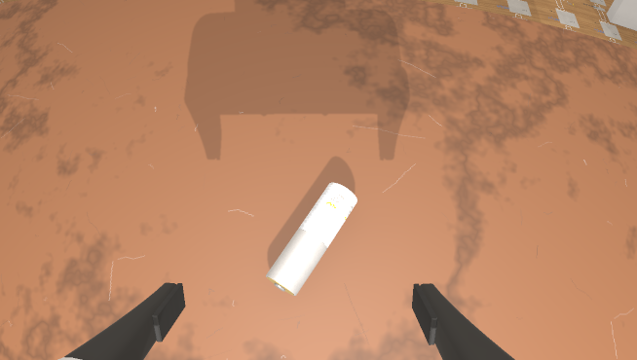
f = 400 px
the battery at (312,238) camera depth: 228 millimetres
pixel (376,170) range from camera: 270 millimetres
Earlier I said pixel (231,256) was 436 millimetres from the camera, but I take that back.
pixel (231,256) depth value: 246 millimetres
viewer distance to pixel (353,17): 338 millimetres
